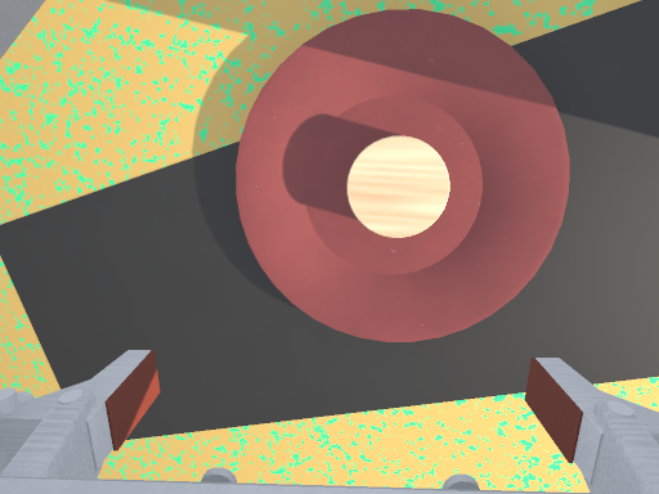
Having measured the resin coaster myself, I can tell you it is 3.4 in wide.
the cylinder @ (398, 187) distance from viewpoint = 8.1 in
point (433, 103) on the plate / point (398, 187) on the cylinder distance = 2.1 in
